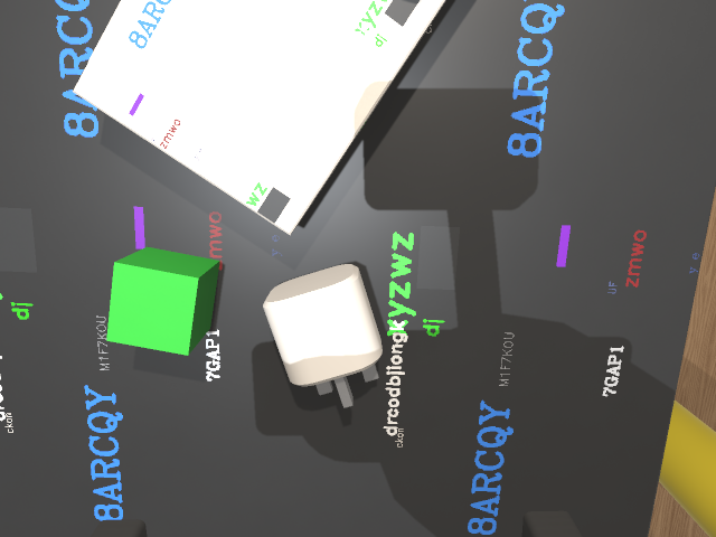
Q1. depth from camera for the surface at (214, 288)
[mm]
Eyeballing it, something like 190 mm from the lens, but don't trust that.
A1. 235

